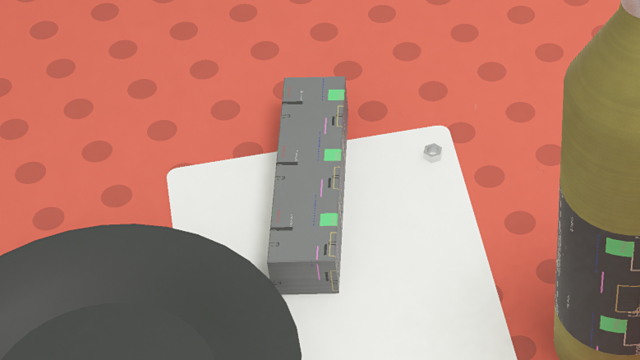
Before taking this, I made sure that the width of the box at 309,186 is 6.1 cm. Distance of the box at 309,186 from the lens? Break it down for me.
Actual size = 6.1 cm (your figure)
Opposite edges: (274, 183), (343, 187)
Size in the image = sqrt((343 - 274)^2 + (187 - 183)^2) = 69 px
Focal length: about 1590 px
Depth = focal length * actual size / size in the image = 1590 * 6.1 / 69 = 140.6 cm
